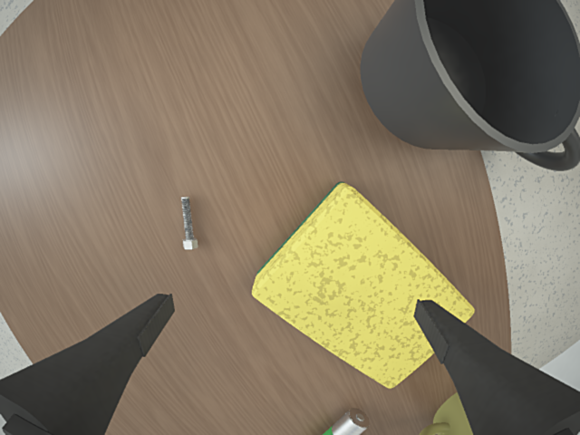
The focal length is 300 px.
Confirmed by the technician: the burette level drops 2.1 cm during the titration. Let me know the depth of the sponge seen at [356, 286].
14.6 cm

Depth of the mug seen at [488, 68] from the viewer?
13.4 cm

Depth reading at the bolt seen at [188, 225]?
16.1 cm

